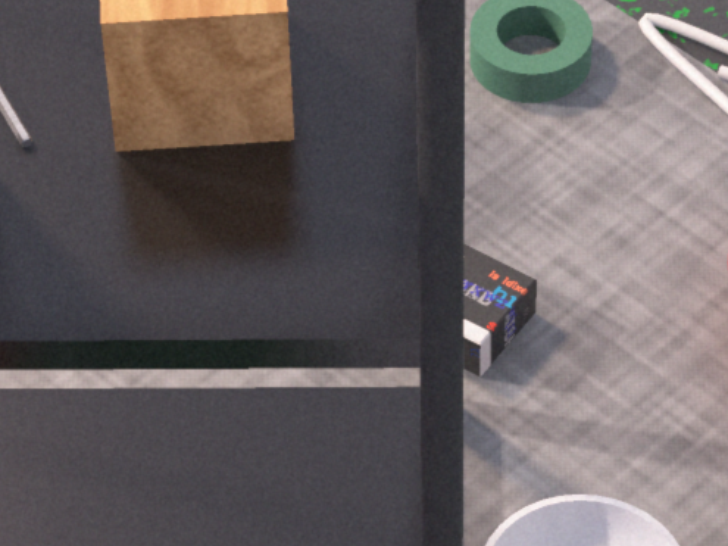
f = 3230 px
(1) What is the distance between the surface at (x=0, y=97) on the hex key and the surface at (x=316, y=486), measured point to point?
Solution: approximately 281 mm
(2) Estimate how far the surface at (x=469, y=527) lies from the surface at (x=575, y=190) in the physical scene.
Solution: approximately 193 mm
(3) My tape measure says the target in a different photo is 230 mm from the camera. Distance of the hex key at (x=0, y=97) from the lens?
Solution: approximately 1110 mm
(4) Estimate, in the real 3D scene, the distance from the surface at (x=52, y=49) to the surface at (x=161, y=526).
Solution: approximately 259 mm
